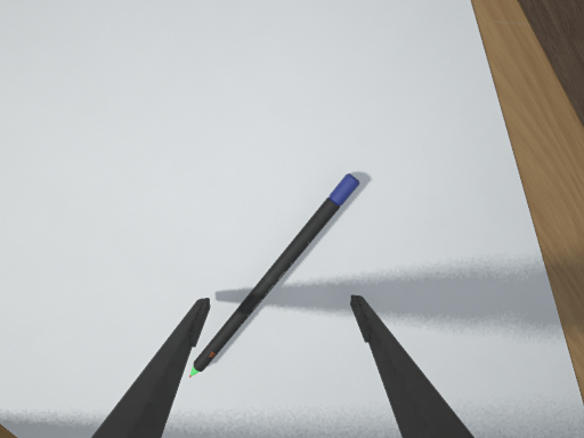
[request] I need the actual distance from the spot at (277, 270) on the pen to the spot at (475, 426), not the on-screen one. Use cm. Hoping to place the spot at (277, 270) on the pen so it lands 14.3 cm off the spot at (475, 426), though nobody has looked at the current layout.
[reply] I'd say 17 cm.
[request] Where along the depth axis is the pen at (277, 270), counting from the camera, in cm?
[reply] Somewhere near 13.5 cm.
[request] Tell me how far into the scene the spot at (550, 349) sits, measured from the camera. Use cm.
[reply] Looks like 16.1 cm.
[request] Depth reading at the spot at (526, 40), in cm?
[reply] About 11.2 cm.
